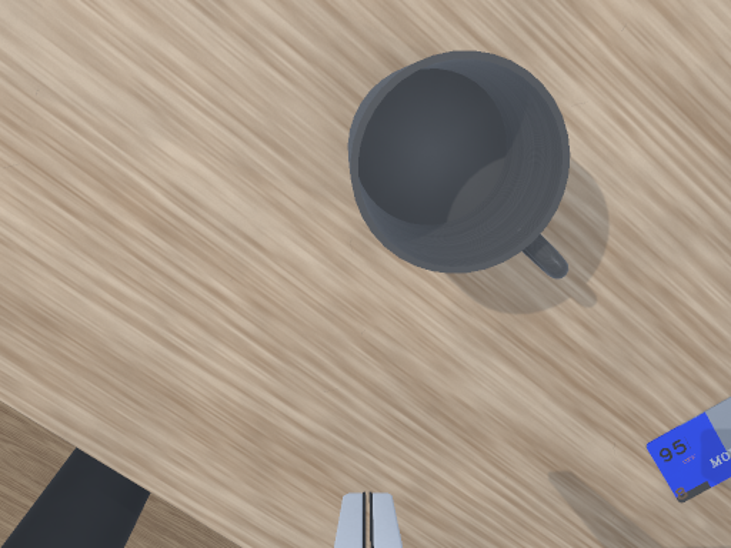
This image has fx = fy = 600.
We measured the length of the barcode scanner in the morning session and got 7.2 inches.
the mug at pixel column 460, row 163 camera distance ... 12.6 inches
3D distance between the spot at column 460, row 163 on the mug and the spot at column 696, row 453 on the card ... 9.6 inches
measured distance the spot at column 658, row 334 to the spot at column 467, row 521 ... 6.7 inches
